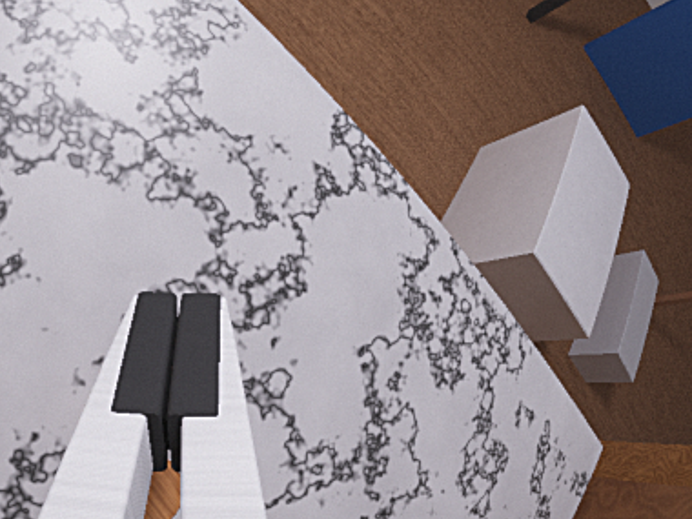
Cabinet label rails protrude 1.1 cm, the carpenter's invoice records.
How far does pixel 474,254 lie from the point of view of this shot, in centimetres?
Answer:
about 130.9 centimetres
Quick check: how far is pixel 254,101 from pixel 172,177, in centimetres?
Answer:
about 7 centimetres
